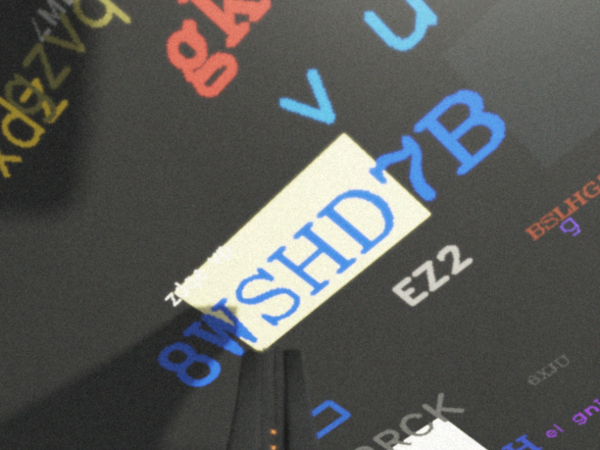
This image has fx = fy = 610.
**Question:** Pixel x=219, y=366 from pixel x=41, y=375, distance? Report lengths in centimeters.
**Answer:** About 5.4 centimetres, straight-line.

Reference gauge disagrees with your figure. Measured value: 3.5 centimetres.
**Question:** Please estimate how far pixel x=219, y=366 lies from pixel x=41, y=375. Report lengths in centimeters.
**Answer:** It comes to 3.5 centimetres.

